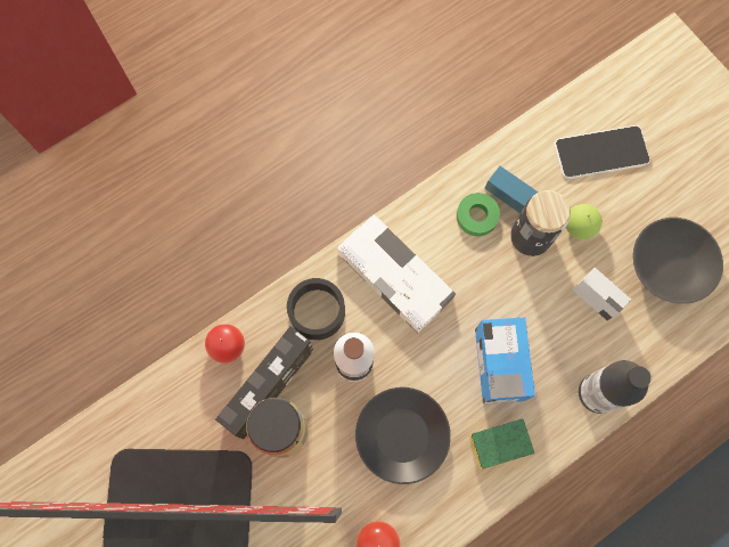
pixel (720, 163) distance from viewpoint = 137 centimeters
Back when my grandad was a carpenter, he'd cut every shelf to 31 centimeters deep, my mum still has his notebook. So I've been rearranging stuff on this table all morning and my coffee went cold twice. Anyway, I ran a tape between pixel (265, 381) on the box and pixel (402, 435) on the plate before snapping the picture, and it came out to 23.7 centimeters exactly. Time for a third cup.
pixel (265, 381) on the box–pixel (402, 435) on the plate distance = 23.7 centimeters
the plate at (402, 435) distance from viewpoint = 124 centimeters
